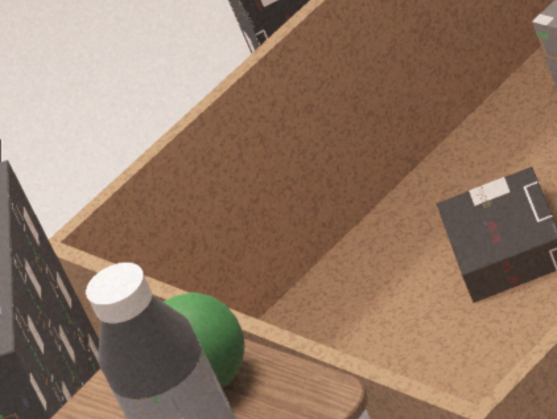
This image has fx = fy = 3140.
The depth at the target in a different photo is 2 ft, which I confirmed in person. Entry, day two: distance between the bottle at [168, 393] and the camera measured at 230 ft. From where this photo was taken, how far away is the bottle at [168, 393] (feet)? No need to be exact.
I think there's been a mix-up: it looks like 5 ft, not 230 ft.
